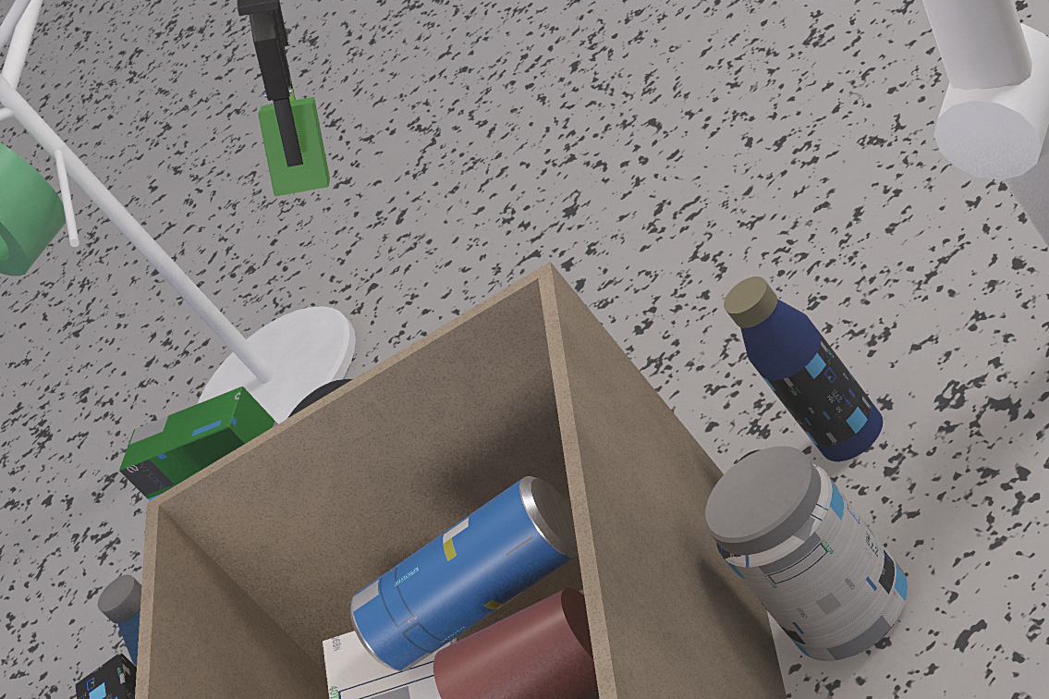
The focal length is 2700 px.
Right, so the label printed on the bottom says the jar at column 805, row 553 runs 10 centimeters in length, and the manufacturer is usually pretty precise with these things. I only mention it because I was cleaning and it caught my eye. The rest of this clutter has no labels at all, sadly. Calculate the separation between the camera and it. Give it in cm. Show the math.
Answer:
True size = 10.0 cm (given)
Edge pixels: (735, 465), (875, 641)
Apparent size = √((875 - 735)² + (641 - 465)²) = 225 px
Depth = focal length × true size / apparent size = 2700 × 10.0 / 225 = 120.0 cm
